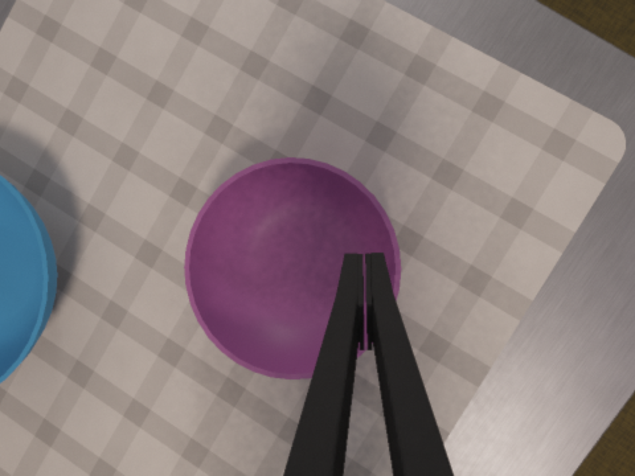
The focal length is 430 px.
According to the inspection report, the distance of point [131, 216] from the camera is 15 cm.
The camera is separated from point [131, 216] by 15 cm.
